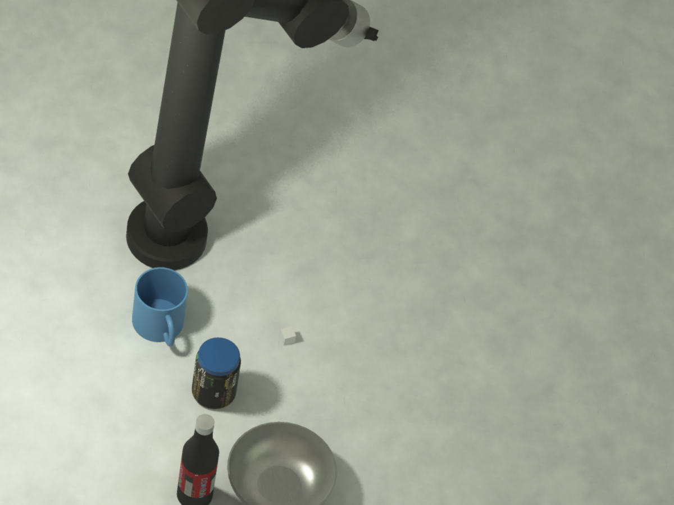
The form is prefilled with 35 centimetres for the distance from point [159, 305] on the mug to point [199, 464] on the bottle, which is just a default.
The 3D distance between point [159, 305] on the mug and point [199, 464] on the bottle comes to 43 centimetres.
